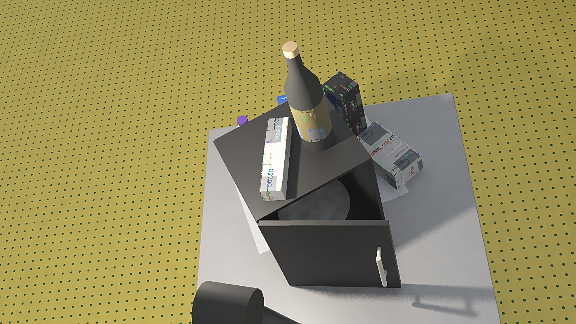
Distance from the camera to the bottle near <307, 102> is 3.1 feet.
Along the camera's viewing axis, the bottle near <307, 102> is 3.1 feet out.
